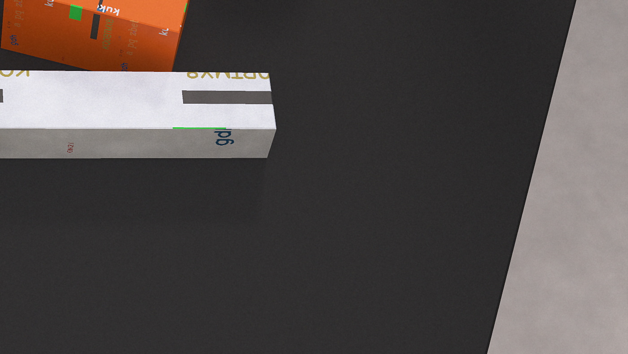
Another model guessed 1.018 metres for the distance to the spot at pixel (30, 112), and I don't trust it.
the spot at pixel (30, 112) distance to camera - 1.129 metres
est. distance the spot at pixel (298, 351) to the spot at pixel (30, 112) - 0.238 metres
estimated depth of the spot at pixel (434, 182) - 1.211 metres
